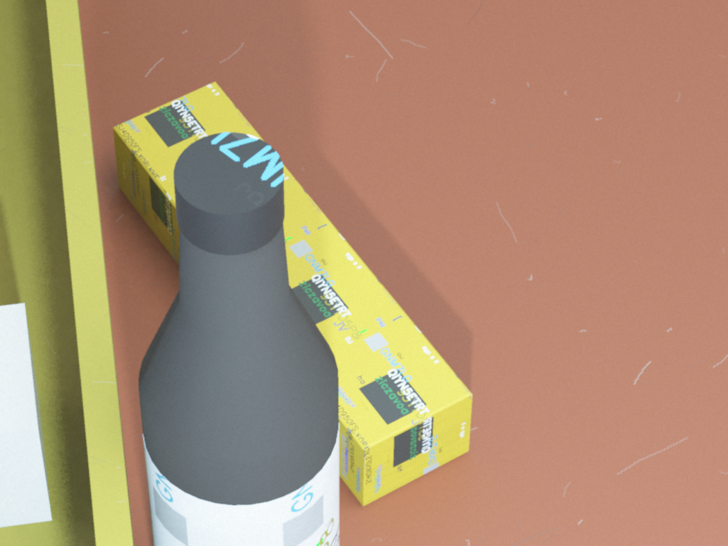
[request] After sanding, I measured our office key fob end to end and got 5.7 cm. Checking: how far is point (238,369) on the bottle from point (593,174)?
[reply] 30.7 cm
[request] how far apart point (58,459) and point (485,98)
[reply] 23.8 cm
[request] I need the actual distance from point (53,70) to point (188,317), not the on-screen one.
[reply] 17.3 cm
